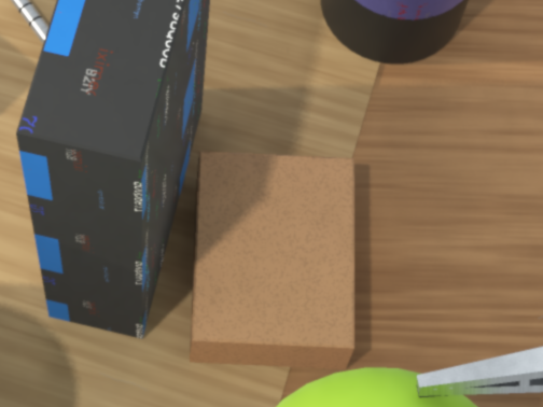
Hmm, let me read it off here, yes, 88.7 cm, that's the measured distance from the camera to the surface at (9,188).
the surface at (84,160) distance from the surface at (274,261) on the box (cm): 21
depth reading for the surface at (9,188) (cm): 88.7
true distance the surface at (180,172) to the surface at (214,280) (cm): 6.3
